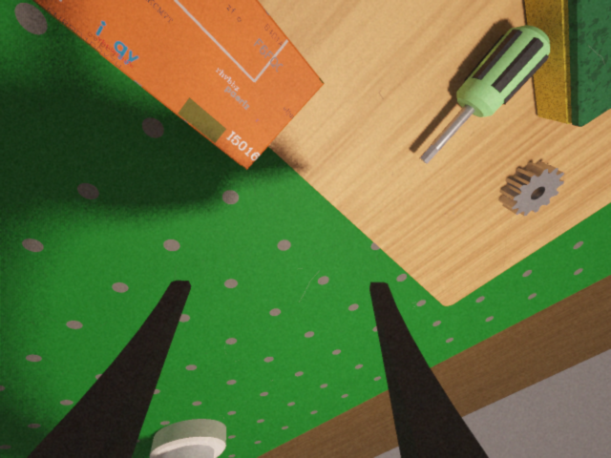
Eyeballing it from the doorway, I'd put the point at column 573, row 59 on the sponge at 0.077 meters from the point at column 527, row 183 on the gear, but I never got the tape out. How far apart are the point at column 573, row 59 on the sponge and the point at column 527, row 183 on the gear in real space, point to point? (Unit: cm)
8.5cm.
